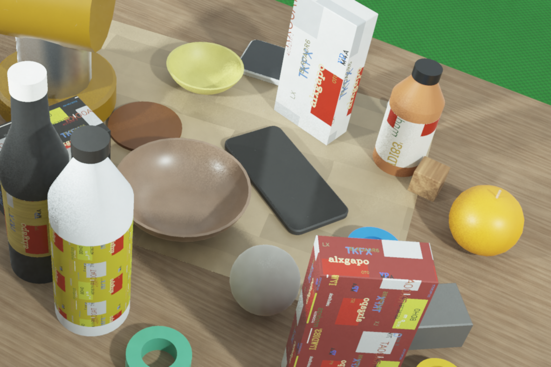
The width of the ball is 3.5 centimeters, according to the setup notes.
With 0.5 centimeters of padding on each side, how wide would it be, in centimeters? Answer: Going by the figure you gave, it's 4.5 centimeters.
